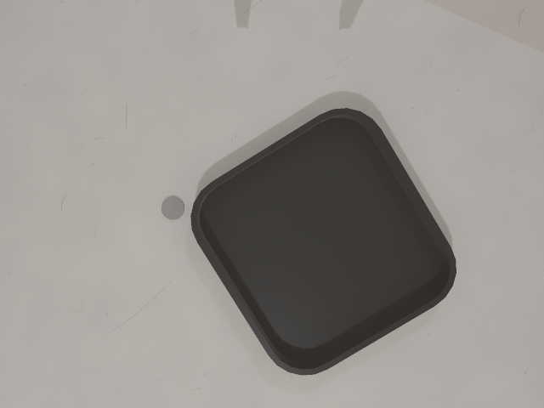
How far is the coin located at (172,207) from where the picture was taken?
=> about 392 millimeters
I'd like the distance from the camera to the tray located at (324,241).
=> about 400 millimeters
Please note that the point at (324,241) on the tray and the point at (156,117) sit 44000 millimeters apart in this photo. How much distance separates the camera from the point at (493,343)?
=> about 418 millimeters
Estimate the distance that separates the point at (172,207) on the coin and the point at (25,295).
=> about 172 millimeters
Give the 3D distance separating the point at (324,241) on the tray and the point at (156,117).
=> About 202 millimeters, going by the photo. Is 44000 millimeters a typo?
